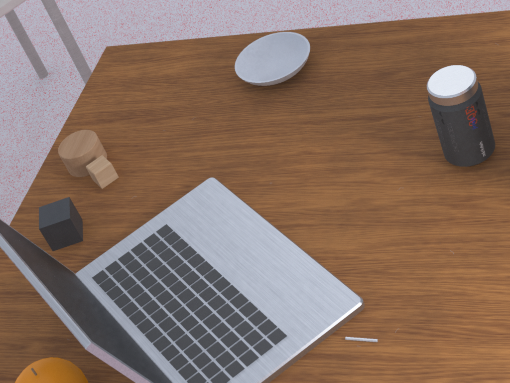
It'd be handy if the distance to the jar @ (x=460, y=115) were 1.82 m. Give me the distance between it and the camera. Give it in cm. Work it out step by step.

Real span ≈ 11.8 cm
Edge pixels: (447, 66), (472, 165)
Span in pixels = √((472 - 447)² + (165 - 66)²) = 102 px
Focal length ≈ 1220 px
Distance = focal length × real span / span in pixels = 1220 × 11.8 / 102 = 141.1 cm
